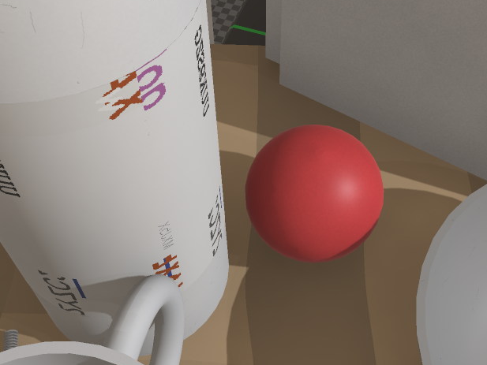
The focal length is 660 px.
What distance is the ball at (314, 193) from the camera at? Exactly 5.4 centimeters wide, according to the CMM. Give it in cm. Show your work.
True size ≈ 5.4 cm (given)
Edges: (245, 193), (383, 193)
Size in pixels = 383 − 245 = 138 px
Distance from the camera = focal length × true size / size in pixels = 660 × 5.4 / 138 = 25.8 cm
